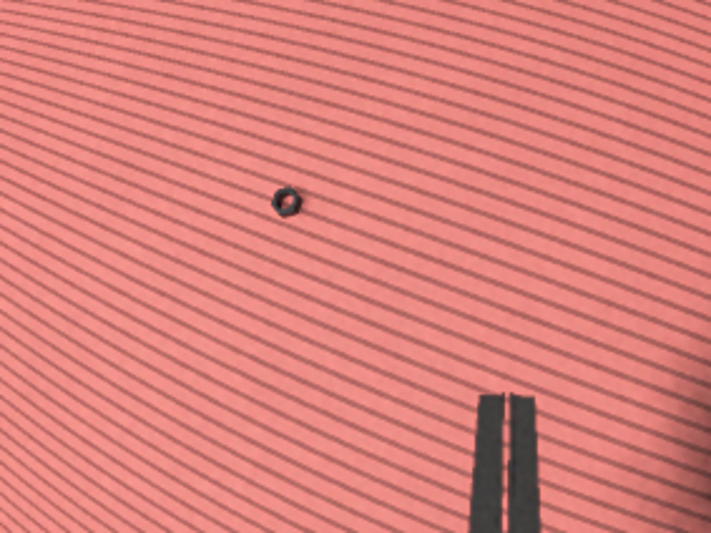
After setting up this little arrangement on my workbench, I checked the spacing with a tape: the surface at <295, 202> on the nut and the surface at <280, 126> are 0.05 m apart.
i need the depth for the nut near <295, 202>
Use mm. 330
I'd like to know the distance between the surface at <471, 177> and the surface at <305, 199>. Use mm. 88
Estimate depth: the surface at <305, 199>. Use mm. 337
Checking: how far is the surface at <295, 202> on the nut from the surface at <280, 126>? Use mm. 50
